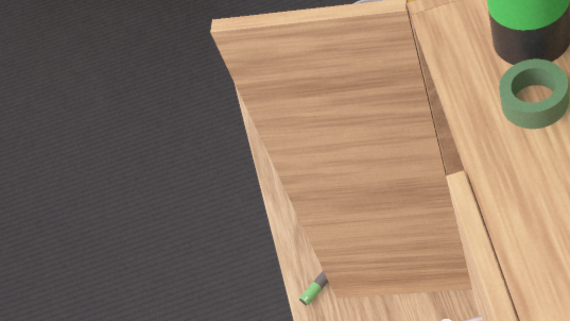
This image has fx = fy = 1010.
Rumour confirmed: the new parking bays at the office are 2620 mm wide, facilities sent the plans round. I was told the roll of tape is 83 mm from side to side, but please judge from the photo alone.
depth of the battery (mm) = 1217
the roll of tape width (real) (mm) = 48
